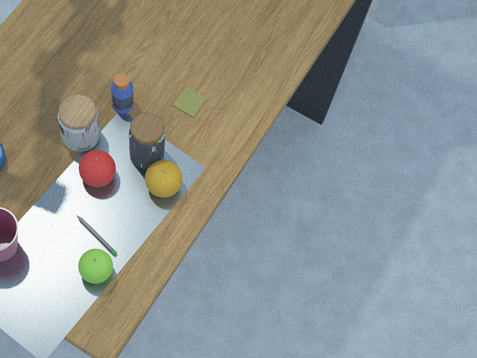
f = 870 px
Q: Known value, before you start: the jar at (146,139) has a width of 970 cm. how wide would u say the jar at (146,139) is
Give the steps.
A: 970 cm can't be right, so I'll go by the picture.
Distance ~ 162.0 cm
Edges: (129, 140), (164, 140)
Apparent size = 164 - 129 = 35 px
Real size = distance * apparent size / focal length = 162.0 * 35 / 870 = 6.5 cm
